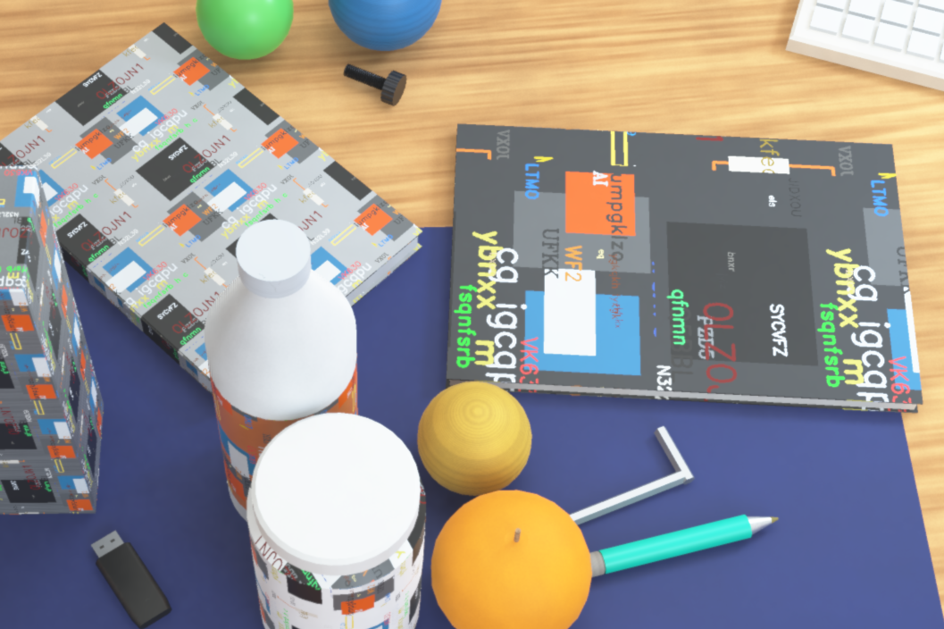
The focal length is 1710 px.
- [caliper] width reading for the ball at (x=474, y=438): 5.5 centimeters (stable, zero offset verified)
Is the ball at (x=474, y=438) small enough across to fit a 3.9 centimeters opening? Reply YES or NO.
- NO
